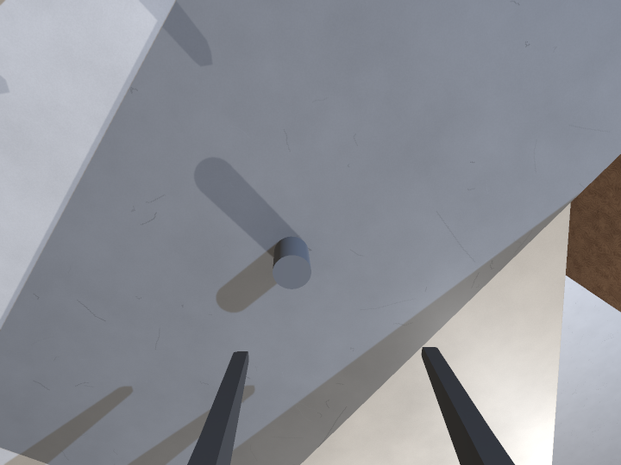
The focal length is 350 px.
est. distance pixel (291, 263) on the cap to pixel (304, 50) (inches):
4
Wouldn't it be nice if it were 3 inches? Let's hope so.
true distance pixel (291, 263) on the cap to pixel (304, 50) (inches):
4
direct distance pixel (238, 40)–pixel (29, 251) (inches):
7
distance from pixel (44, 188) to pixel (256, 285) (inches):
5
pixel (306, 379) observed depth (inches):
11
